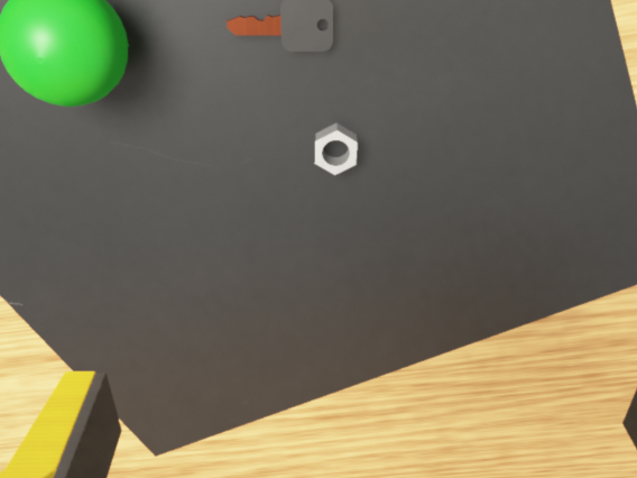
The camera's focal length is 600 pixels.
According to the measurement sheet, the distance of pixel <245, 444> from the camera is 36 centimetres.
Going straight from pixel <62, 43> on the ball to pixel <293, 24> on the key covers 8.4 centimetres.
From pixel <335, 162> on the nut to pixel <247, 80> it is 5 centimetres.
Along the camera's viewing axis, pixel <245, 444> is 36 centimetres out.
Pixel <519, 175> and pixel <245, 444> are 22.4 centimetres apart.
